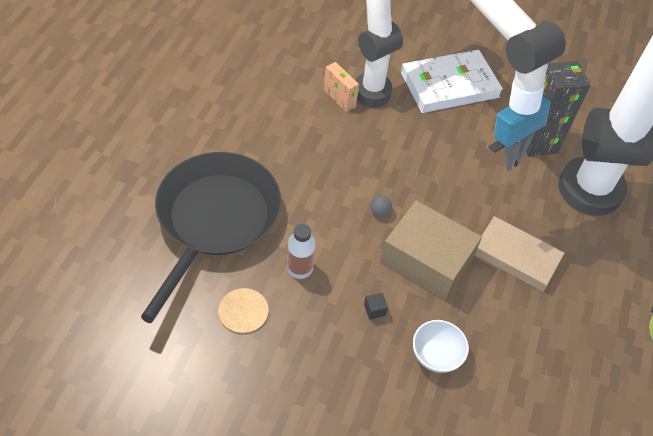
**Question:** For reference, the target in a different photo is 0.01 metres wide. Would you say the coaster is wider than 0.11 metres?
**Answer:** nope

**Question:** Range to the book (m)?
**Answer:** 1.72

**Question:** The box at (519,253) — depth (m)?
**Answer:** 1.47

